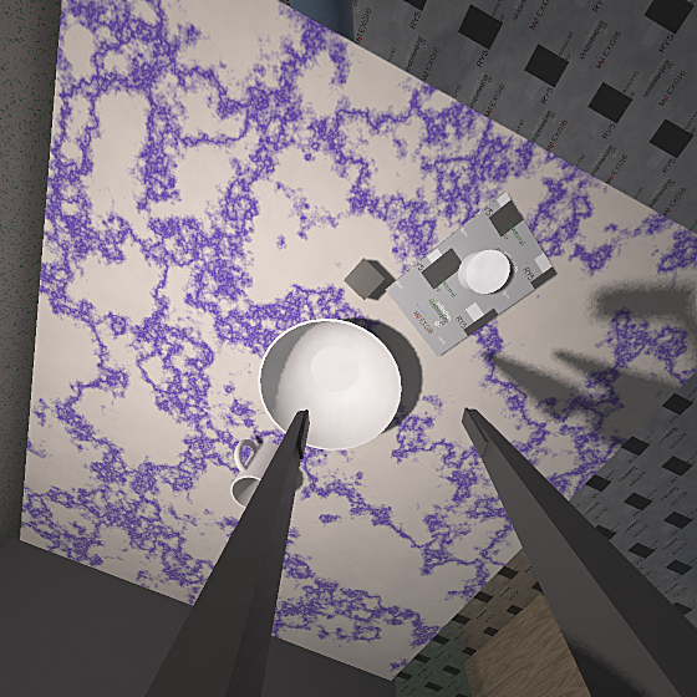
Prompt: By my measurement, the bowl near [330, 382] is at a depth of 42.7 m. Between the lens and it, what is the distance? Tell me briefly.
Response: 42.7 m can't be right. It looks like about 42.7 cm.

